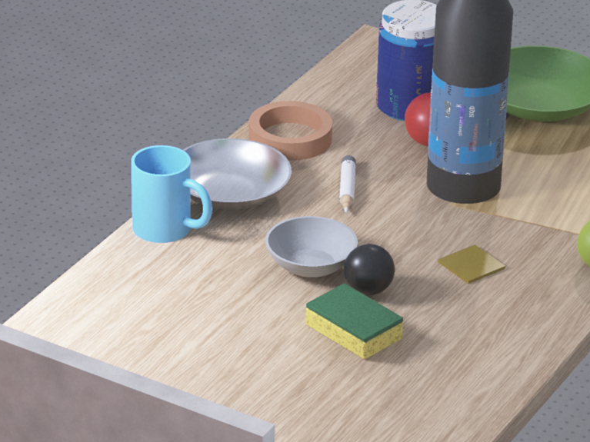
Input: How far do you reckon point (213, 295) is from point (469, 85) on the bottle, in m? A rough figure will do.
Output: 0.4
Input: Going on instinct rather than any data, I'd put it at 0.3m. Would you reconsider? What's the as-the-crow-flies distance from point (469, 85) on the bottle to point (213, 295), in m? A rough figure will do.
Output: 0.4
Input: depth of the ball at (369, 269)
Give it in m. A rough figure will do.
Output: 3.1
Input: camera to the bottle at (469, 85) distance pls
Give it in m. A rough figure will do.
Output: 3.2
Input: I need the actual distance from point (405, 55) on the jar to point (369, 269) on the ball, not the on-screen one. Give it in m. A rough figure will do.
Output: 0.4
